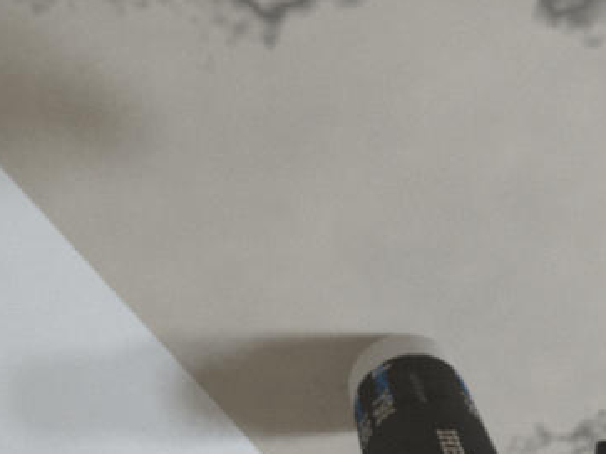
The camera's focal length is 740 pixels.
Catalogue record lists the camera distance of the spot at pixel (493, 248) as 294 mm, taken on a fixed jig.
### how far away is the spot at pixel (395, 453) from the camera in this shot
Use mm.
around 242 mm

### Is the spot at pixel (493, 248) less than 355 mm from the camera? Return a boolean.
true

